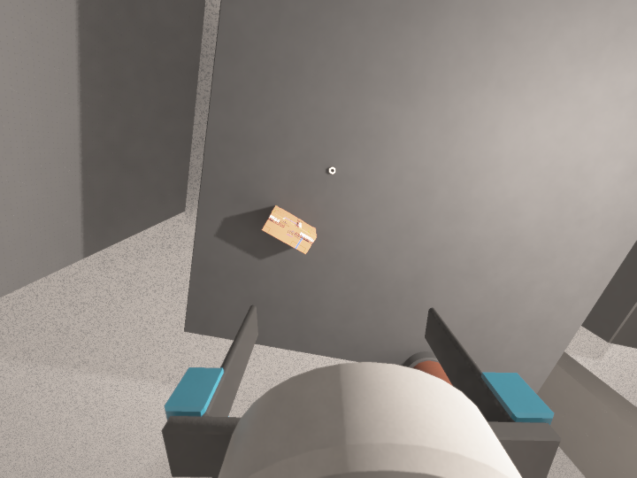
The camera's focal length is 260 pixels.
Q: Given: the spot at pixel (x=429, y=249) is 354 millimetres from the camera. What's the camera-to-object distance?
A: 354 millimetres
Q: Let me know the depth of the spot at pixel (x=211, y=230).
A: 334 millimetres
